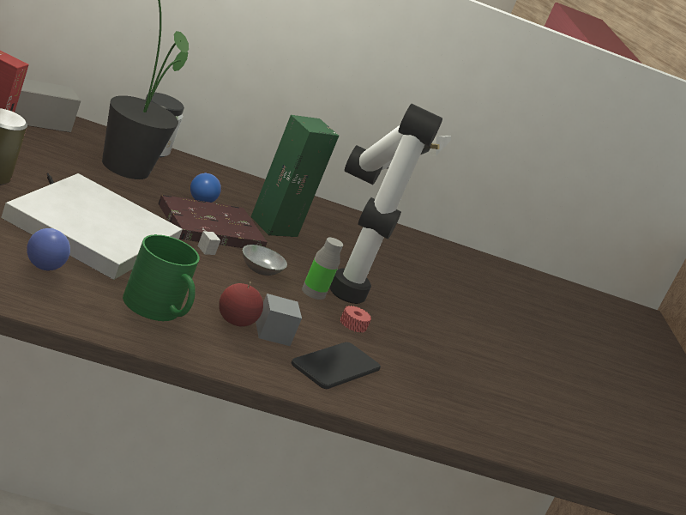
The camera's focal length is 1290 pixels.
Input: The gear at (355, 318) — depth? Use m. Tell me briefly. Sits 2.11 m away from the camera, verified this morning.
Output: The camera depth at the gear at (355, 318) is 2.11 m.
